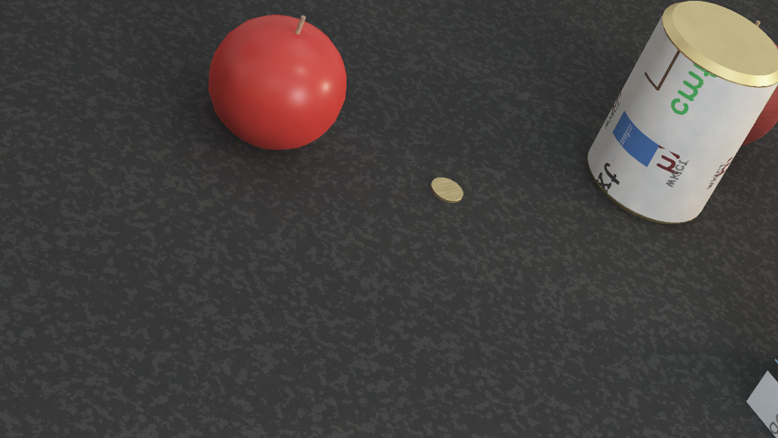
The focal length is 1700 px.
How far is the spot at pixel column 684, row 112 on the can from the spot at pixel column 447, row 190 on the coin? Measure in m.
Approximately 0.136 m.
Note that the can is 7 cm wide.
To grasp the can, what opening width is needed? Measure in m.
Based on your figure, 0.07 m.
